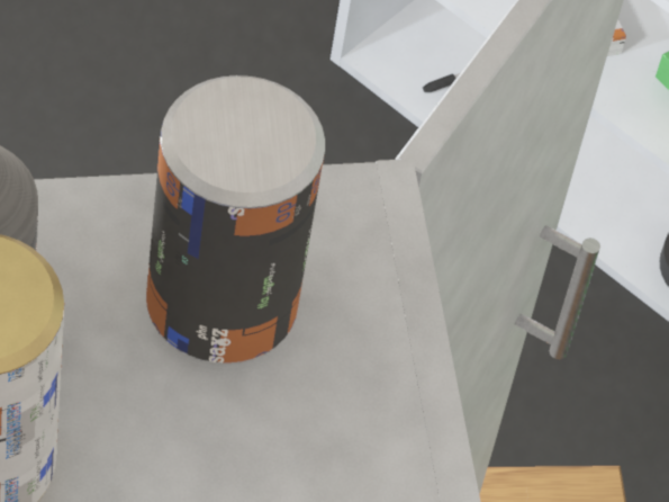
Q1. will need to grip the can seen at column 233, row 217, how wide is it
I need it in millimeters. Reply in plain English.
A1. Maybe 64 mm.

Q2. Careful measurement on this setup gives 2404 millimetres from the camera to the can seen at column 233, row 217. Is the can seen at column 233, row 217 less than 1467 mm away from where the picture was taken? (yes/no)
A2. No.

